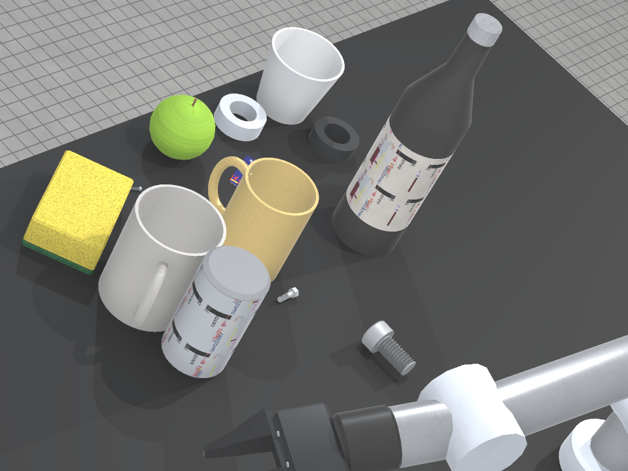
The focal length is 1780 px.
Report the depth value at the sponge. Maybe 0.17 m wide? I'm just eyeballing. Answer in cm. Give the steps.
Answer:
Actual size ≈ 7.3 cm
Endpoints: (42, 196), (112, 227)
Size in the image = √((112 - 42)² + (227 - 196)²) = 77 px
Distance from the camera = focal length × actual size / size in the image = 1780 × 7.3 / 77 = 168.8 cm
